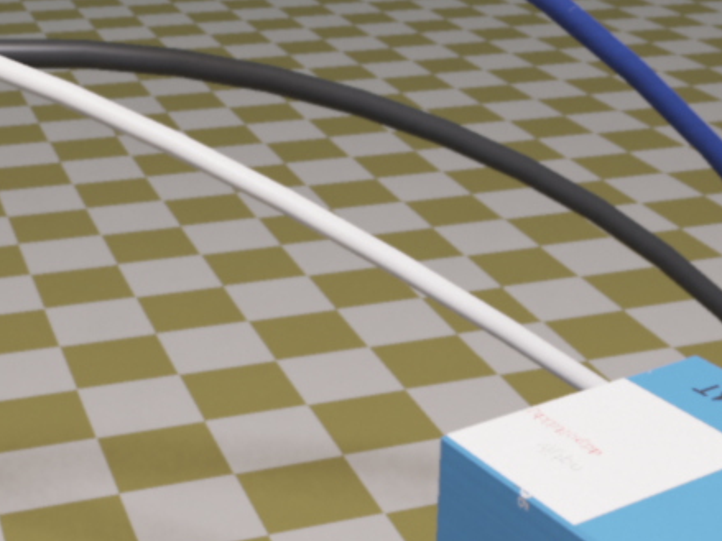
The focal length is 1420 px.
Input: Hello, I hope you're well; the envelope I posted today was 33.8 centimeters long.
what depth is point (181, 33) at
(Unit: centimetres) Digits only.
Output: 137.2
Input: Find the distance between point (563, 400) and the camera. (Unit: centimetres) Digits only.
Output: 26.4
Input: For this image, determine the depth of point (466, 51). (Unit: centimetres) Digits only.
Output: 132.6
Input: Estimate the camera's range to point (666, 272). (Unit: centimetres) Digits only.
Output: 44.2
